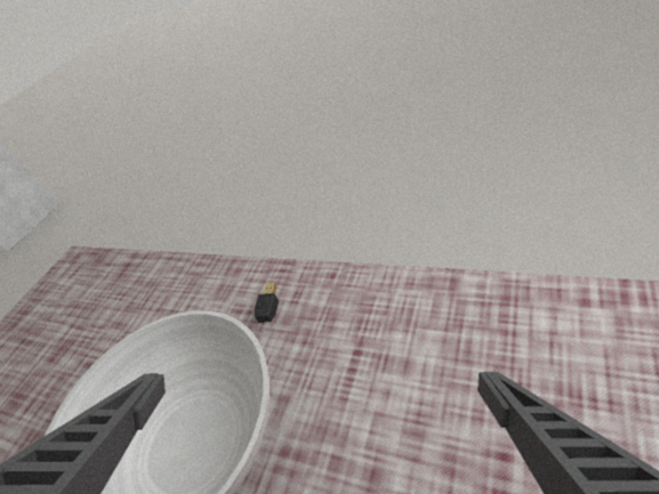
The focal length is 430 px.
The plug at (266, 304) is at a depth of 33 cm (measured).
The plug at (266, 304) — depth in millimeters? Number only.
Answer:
330
